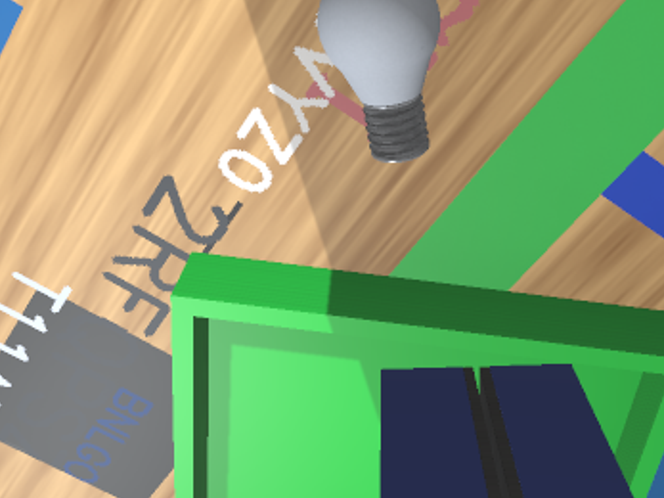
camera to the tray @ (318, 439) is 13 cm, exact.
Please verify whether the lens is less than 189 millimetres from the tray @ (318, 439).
Yes.

